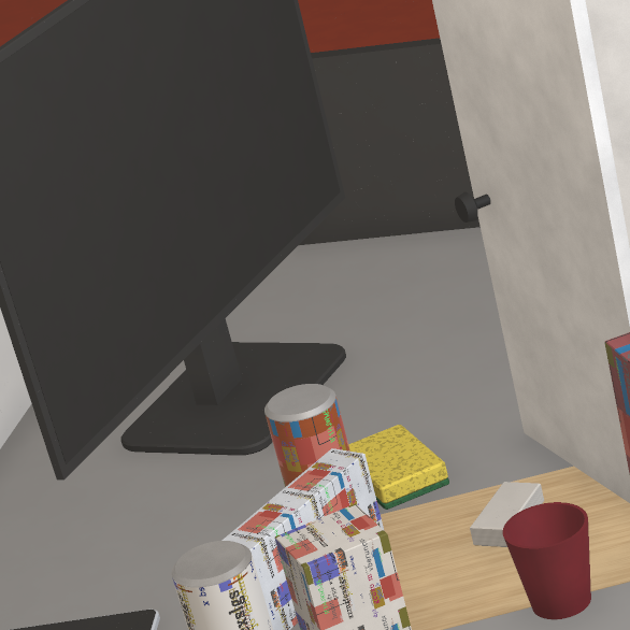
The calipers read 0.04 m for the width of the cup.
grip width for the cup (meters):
0.04
